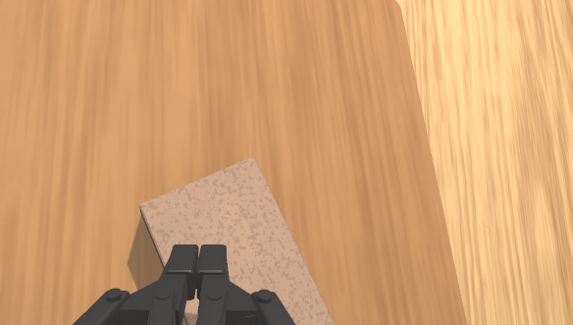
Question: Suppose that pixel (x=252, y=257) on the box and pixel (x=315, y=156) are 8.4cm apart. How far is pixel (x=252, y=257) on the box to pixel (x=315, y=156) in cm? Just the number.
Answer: 8.4

